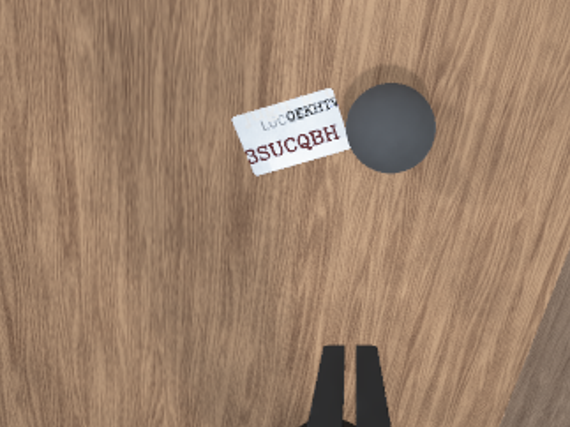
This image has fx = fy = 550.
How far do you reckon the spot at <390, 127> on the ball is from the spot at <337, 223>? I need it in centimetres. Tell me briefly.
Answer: Roughly 13.5 cm in a straight line.
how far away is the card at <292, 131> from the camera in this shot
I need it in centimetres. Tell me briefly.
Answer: Somewhere near 45.8 cm.
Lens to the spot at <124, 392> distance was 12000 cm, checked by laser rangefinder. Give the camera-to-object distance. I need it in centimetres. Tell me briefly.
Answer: 12000 cm can't be right. It looks like about 60.7 cm.
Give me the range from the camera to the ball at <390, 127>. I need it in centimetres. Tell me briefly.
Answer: Somewhere near 38 cm.
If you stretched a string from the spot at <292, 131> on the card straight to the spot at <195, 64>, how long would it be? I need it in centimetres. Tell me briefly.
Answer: That's roughly 9.1 cm.
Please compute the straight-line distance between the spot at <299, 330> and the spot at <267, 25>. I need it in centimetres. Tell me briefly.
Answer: ~29.1 cm
